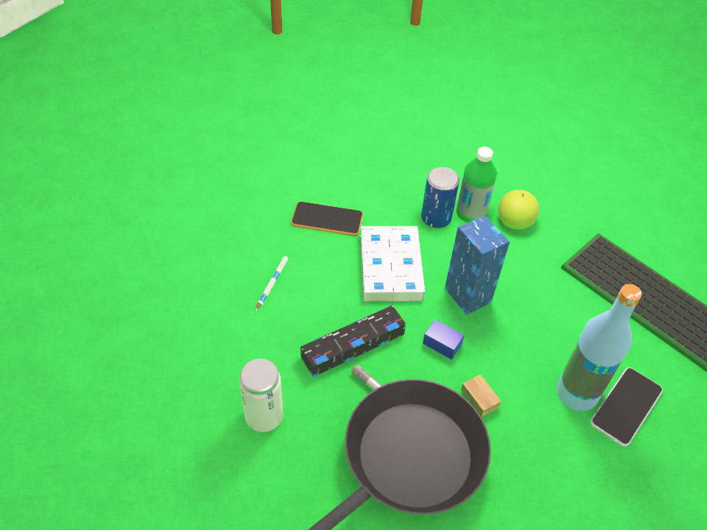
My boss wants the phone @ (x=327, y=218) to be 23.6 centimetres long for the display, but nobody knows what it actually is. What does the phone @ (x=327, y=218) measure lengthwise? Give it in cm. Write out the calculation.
Depth ≈ 158.9 cm
Edge pixels: (293, 213), (360, 223)
Size in pixels = √((360 - 293)² + (223 - 213)²) = 68 px
Focal length ≈ 750 px
Actual size = depth · size in pixels / focal length = 158.9 · 68 / 750 = 14.4 cm
